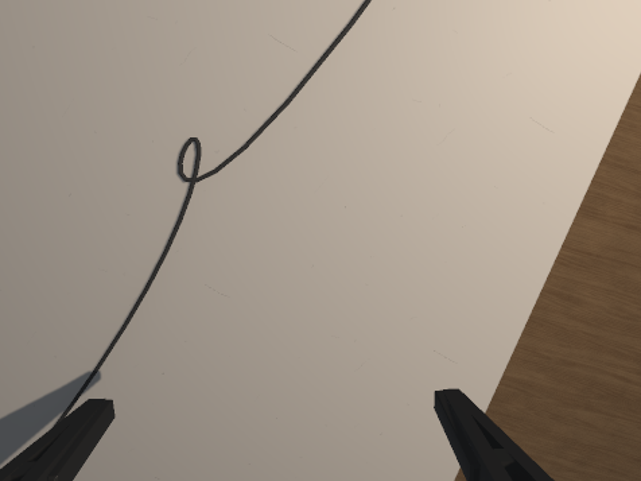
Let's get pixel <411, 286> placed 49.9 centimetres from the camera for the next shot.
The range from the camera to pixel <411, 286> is 31.3 centimetres.
